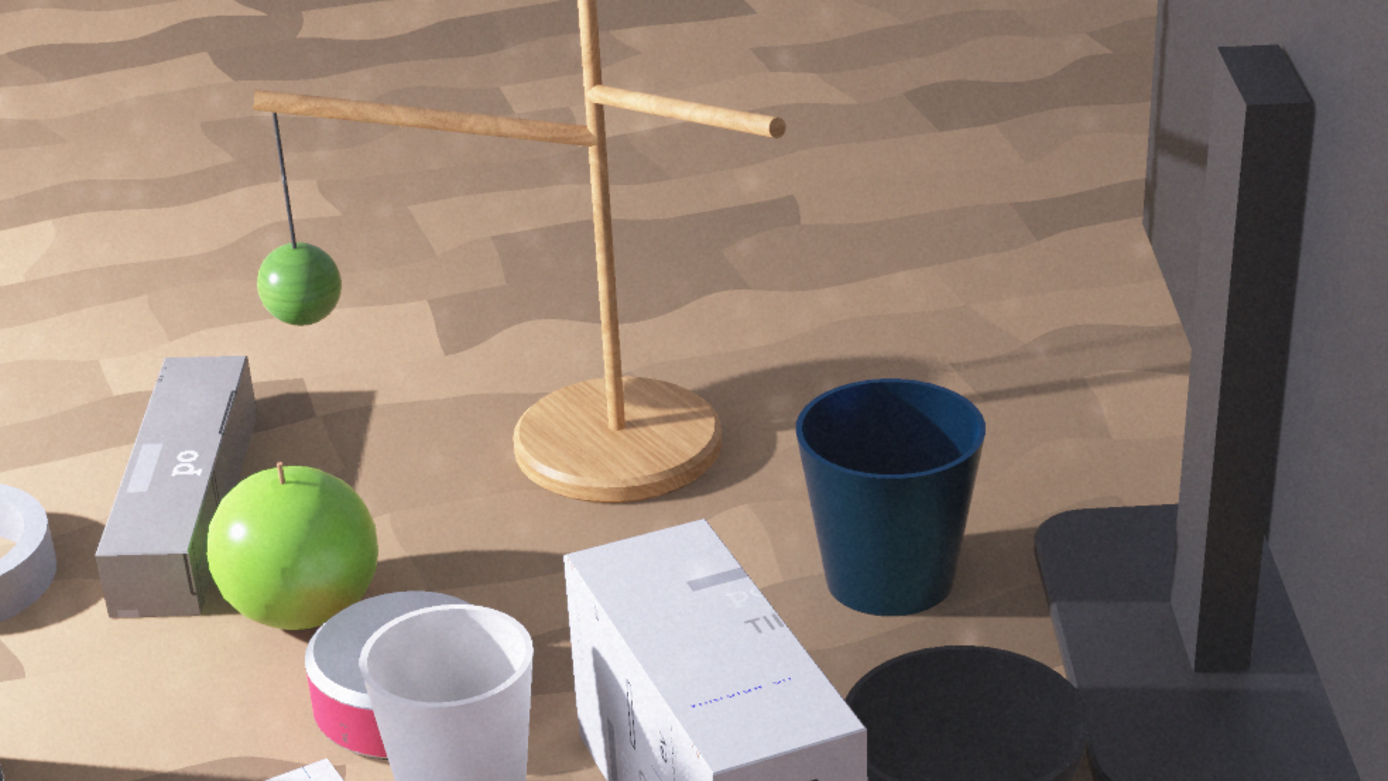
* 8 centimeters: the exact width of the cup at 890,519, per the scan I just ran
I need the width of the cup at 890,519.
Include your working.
True span = 8.0 cm, as given
So the width is 8.0 cm.
